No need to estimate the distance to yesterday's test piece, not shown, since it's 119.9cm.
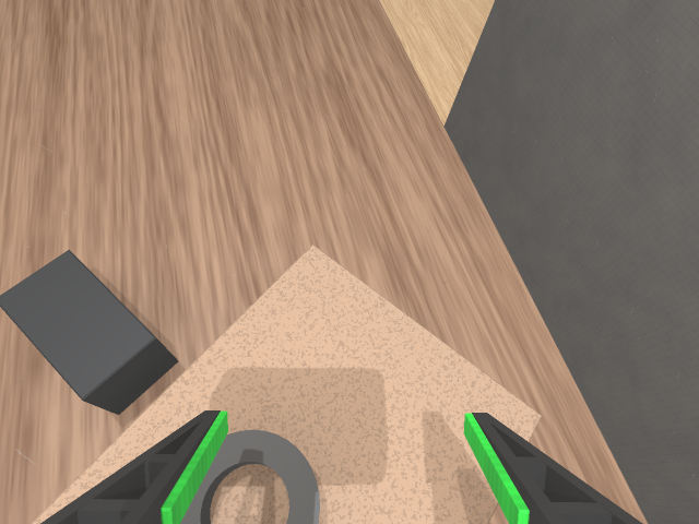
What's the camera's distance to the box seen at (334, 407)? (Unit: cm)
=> 19.2cm
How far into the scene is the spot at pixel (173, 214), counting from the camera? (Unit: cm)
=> 31.5cm
